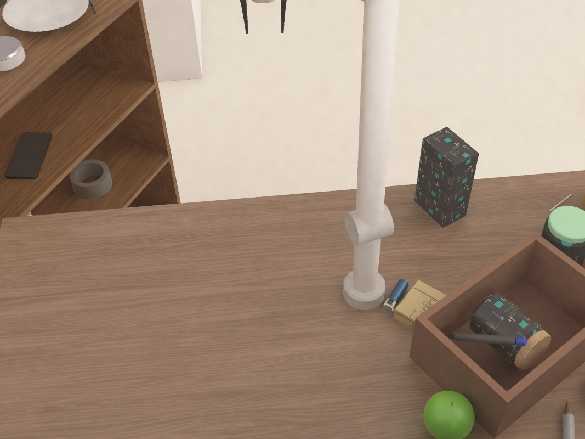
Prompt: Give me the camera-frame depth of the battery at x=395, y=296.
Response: 56.2 inches.

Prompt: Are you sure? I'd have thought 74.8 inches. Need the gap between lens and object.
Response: 56.2 inches.

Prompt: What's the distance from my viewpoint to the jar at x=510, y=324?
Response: 49.3 inches.

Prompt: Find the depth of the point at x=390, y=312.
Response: 56.1 inches.

